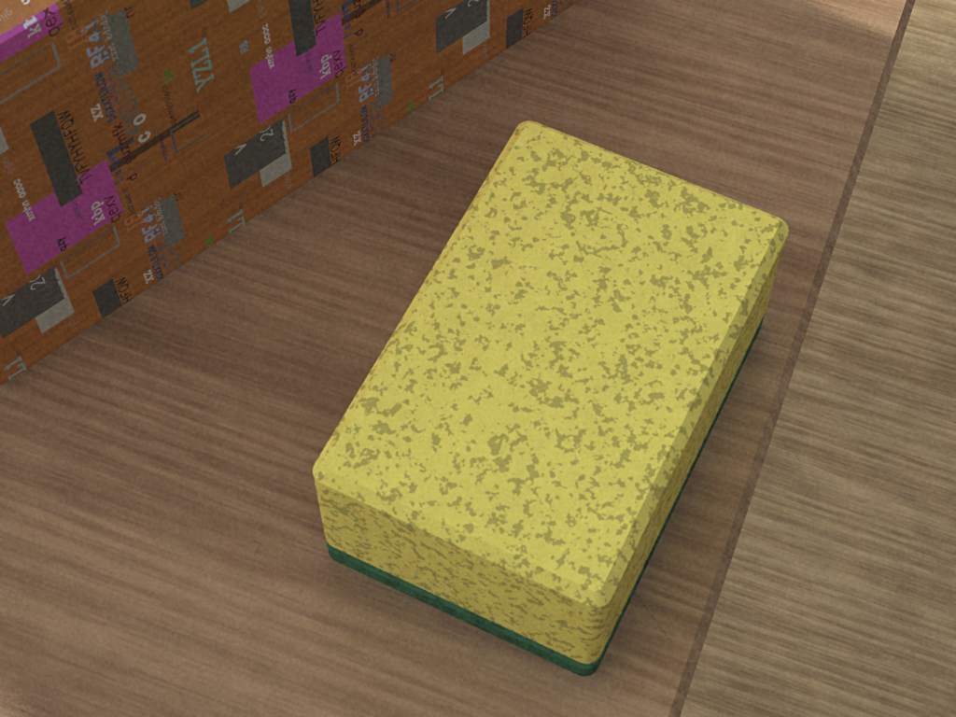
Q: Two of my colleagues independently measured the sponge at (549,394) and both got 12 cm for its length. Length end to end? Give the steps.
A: Real span = 12.0 cm, as given
So the length is 12.0 cm.
